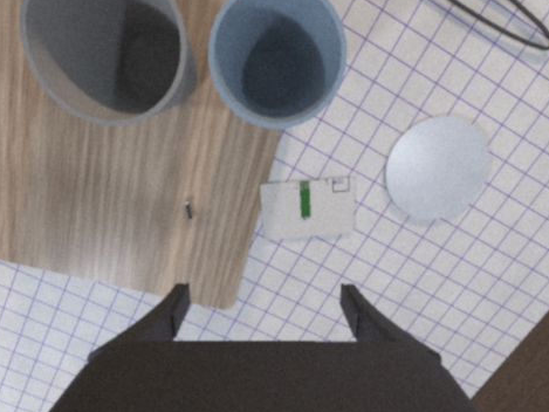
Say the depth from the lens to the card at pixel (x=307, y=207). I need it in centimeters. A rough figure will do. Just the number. 30
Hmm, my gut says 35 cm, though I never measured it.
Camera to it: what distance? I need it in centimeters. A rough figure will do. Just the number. 30
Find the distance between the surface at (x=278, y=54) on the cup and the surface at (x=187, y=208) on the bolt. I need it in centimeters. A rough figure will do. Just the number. 15
